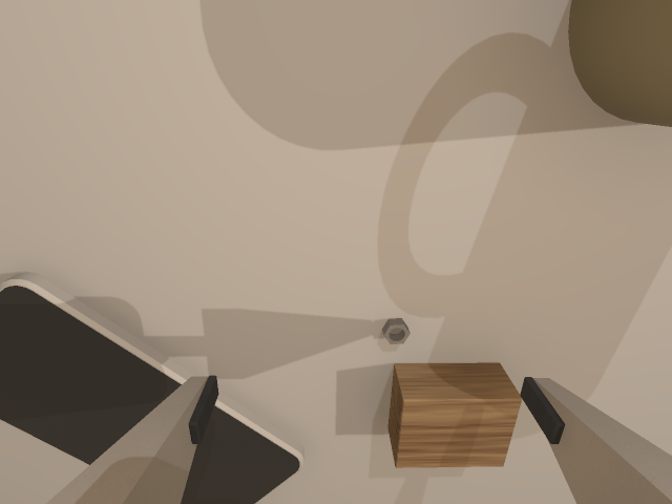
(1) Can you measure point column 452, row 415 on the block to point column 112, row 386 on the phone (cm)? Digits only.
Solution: 14.2
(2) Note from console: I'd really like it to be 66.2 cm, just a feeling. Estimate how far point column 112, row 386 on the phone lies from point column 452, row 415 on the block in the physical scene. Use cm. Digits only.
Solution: 14.2
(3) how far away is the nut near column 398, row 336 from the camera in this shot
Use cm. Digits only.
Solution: 16.3
